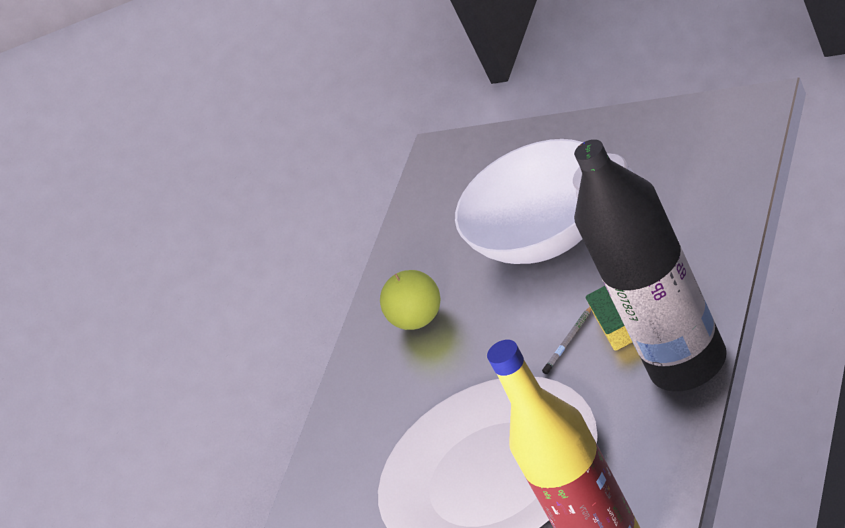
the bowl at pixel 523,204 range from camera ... 8.7 ft.
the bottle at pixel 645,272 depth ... 7.3 ft.
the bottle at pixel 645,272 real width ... 0.3 ft.
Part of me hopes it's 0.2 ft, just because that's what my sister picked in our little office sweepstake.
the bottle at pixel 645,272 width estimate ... 0.3 ft.
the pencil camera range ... 8 ft.
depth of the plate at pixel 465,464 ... 7.8 ft.
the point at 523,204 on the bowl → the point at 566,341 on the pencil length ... 0.9 ft.
